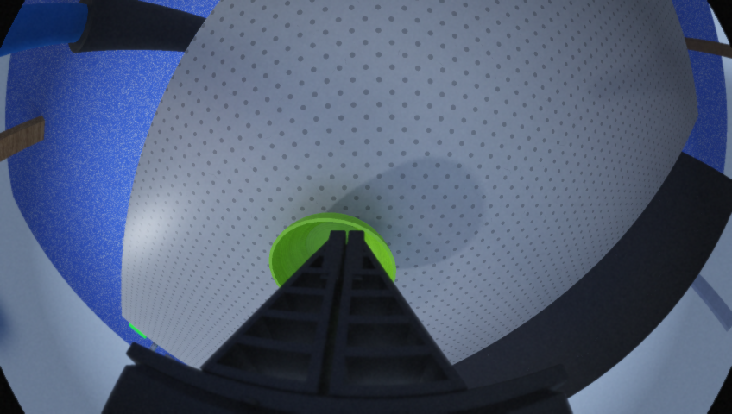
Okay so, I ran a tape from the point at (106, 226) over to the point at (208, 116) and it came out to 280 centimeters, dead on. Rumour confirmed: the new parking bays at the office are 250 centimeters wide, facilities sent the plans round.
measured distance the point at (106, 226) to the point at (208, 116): 280 centimeters
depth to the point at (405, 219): 34.4 centimeters
